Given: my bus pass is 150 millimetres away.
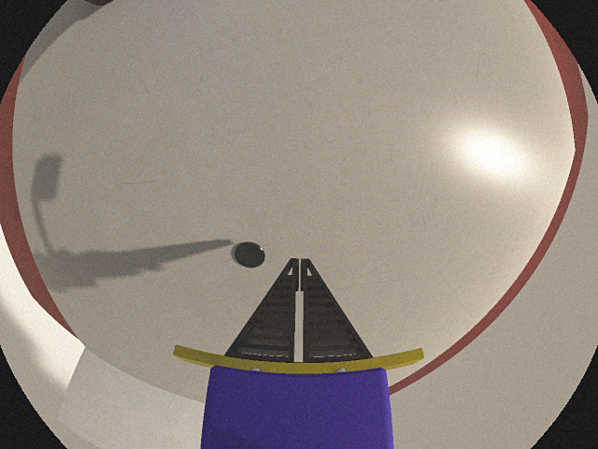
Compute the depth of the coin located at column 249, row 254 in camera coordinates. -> about 151 millimetres
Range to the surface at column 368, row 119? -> about 112 millimetres
